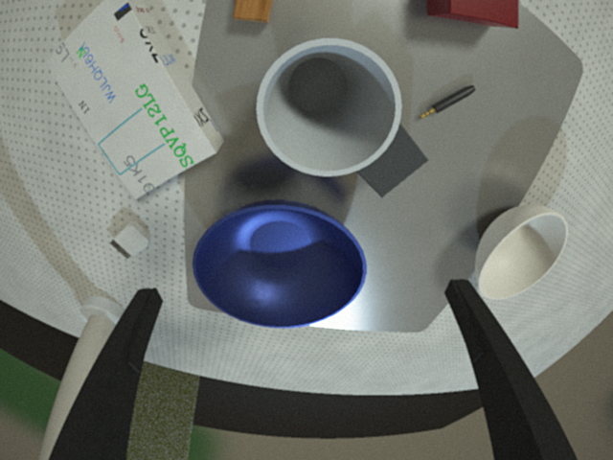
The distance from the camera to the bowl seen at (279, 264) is 28.6 cm.
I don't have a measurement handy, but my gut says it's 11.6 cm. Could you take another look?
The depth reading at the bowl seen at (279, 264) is 28.6 cm.
